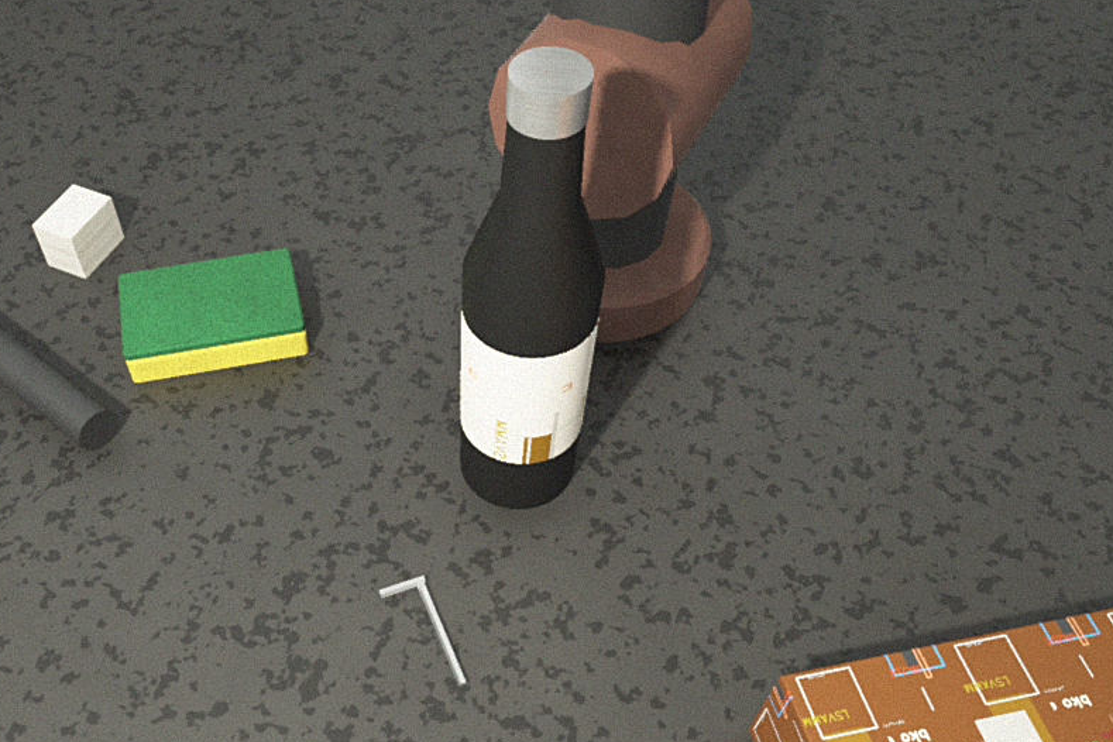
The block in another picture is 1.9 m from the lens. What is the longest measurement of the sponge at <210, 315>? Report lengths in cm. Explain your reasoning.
Distance from the camera ≈ 59.1 cm
Edge pixels: (122, 329), (299, 300)
Size in pixels = √((299 − 122)² + (329 − 300)²) = 179 px
Focal length ≈ 1060 px
True size = distance from the camera × size in pixels ÷ focal length = 59.1 × 179 ÷ 1060 = 10.0 cm
